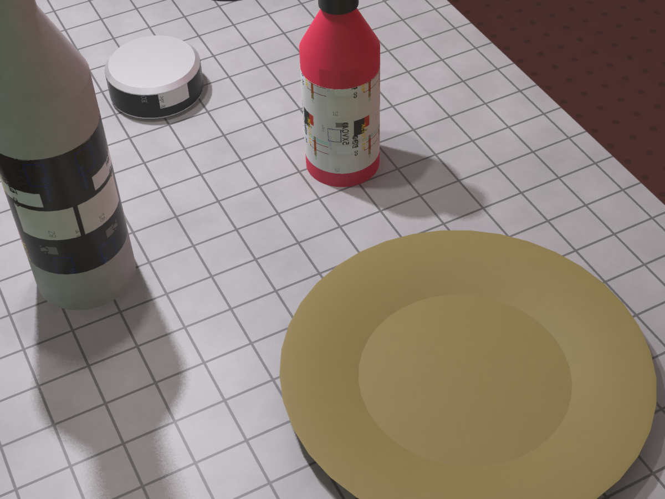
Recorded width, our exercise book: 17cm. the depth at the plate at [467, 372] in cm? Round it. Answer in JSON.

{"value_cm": 74}

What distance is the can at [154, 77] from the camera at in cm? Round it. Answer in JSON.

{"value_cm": 93}

